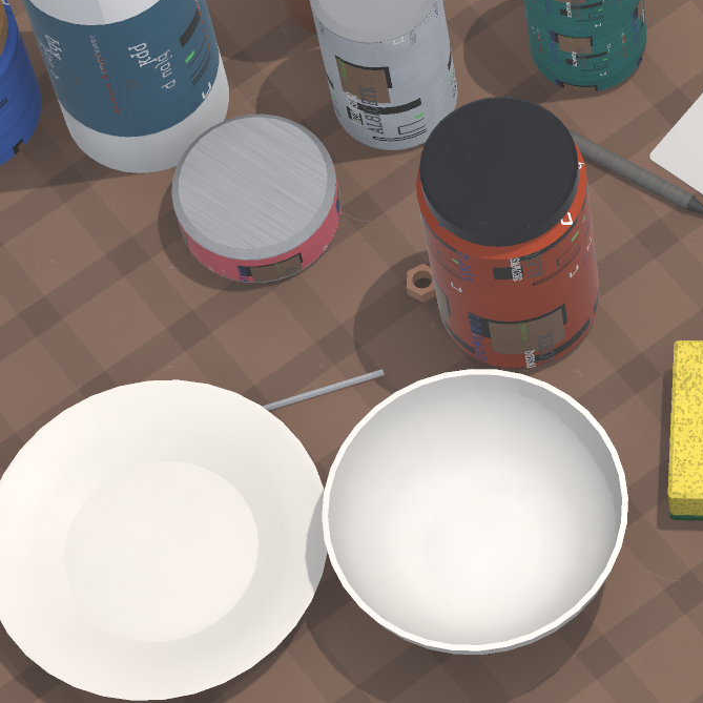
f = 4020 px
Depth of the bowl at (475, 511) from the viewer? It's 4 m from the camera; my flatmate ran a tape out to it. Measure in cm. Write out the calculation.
Distance ≈ 400.0 cm (your figure)
No estimate is needed, so the answer is 400.0 cm.
